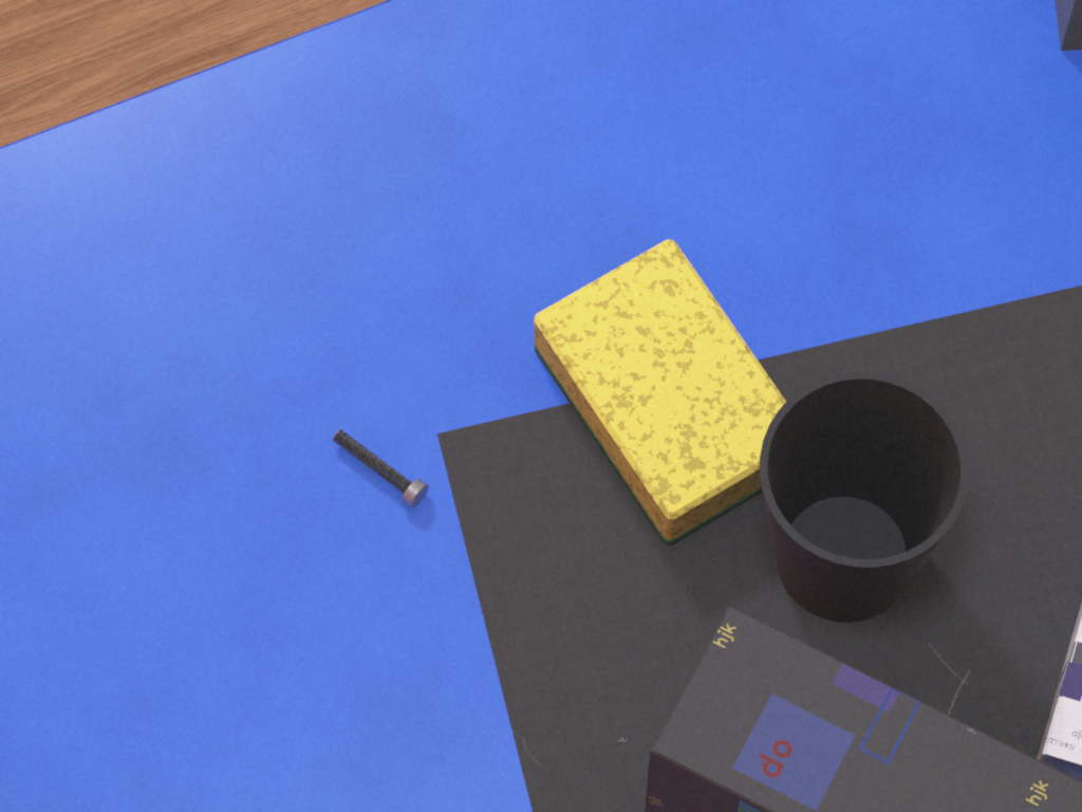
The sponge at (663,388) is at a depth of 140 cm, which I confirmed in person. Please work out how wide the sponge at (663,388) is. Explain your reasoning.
Depth = 140.0 cm (your figure)
Edges: (594, 440), (743, 340)
Span in pixels = √((743 − 594)² + (440 − 340)²) = 179 px
Focal length ≈ 3650 px
True span = depth × span in pixels ÷ focal length = 140.0 × 179 ÷ 3650 = 6.9 cm
